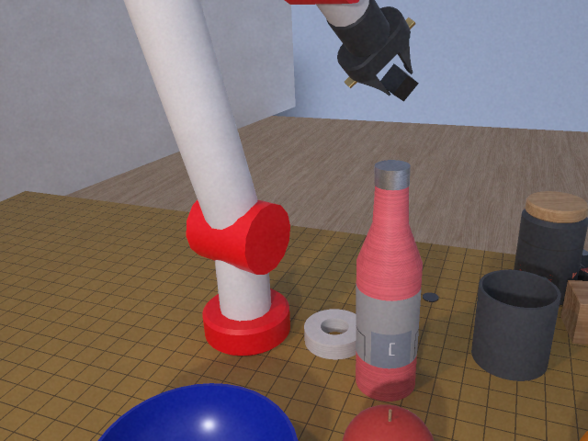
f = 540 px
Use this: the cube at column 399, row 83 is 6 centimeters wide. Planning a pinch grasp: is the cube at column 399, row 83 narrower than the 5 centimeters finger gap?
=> No.
